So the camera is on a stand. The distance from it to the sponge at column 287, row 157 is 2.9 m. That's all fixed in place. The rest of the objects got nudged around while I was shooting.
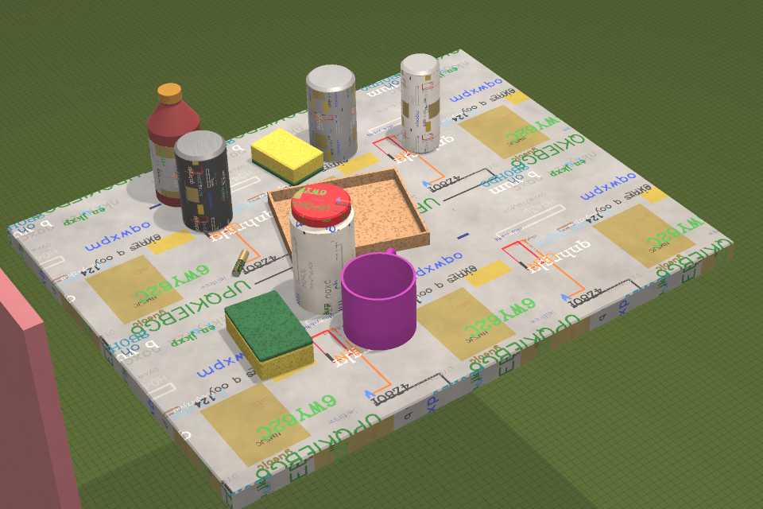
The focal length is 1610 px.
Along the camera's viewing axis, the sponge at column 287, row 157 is 2.9 m out.
